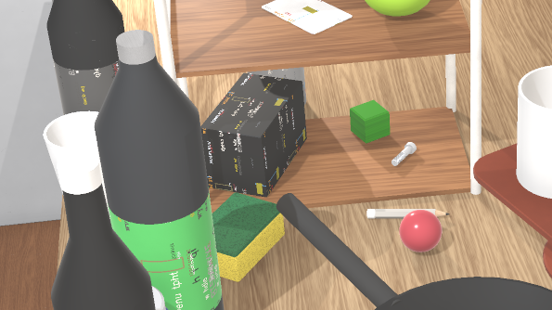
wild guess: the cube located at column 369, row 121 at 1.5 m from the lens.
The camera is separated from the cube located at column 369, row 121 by 1.59 m.
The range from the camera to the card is 1.5 m.
